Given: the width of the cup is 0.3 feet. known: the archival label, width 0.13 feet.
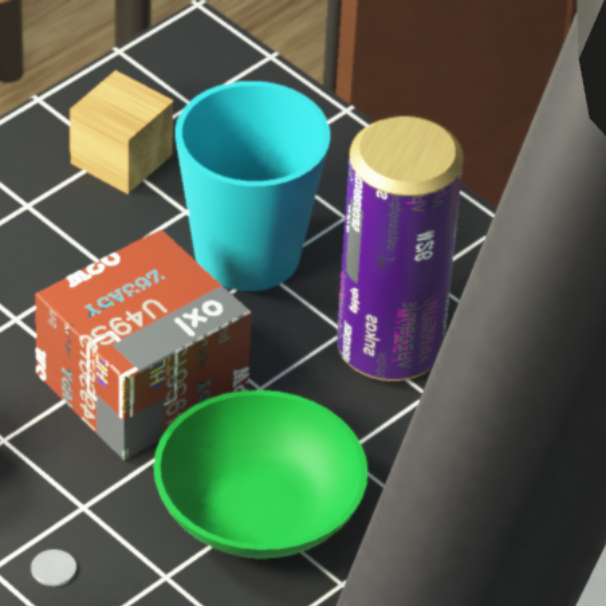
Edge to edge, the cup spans 0.3 feet.
